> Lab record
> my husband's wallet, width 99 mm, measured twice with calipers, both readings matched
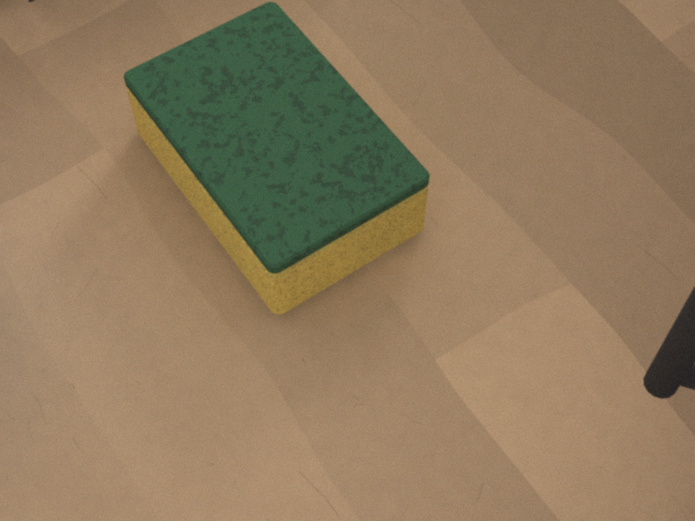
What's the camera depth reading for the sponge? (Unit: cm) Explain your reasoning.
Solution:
Physical span ≈ 7.9 cm
Opposite edges: (195, 209), (354, 90)
Span in pixels = sqrt((354 - 195)^2 + (209 - 90)^2) = 199 px
Focal length ≈ 1090 px
Distance from the camera = focal length * physical span / span in pixels = 1090 * 7.9 / 199 = 43.3 cm
